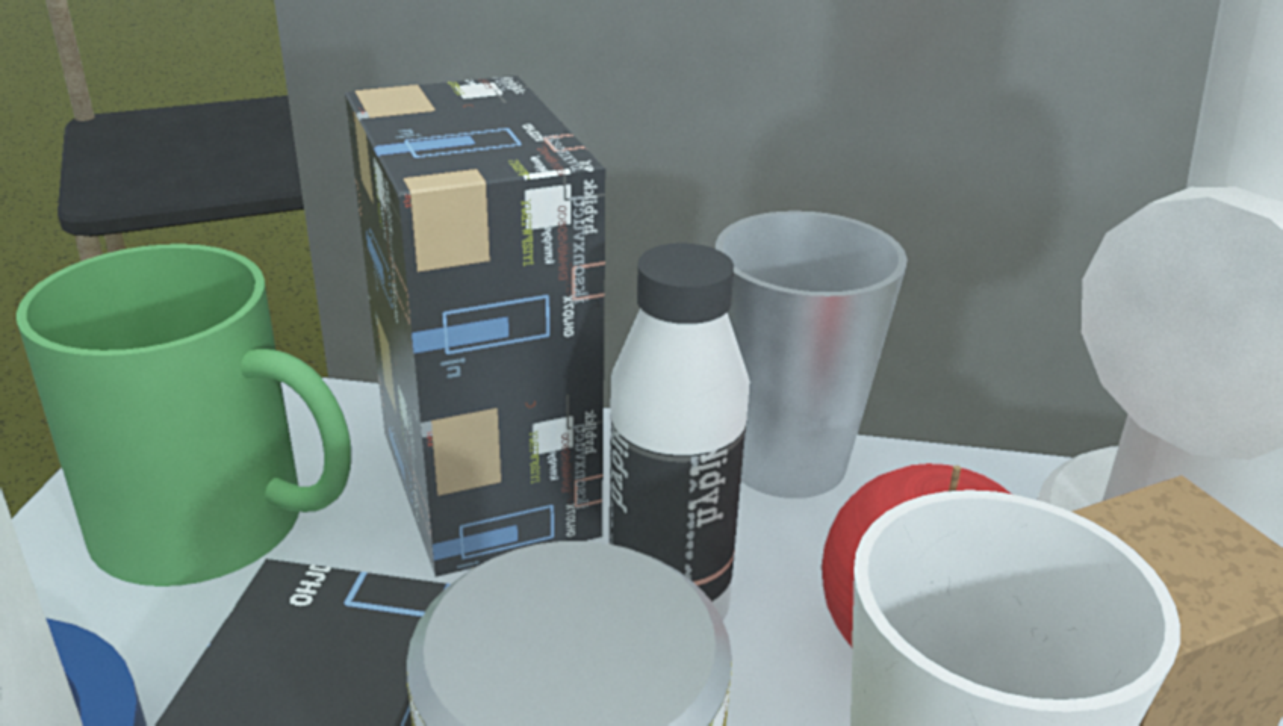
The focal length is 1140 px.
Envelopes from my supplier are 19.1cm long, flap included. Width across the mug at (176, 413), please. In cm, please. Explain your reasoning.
Distance: about 40.0 cm
Edges: (57, 447), (311, 370)
Apparent size = sqrt((311 - 57)^2 + (447 - 370)^2) = 265 px
Real size = distance * apparent size / focal length = 40.0 * 265 / 1140 = 9.3 cm
